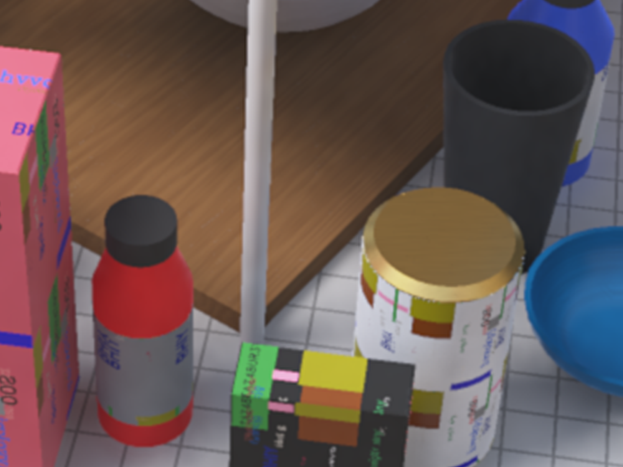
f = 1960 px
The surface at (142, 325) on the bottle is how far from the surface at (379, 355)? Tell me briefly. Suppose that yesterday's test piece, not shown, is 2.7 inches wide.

Somewhere around 3.9 inches.

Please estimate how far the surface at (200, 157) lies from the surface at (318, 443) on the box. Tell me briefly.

I get 9.3 inches.

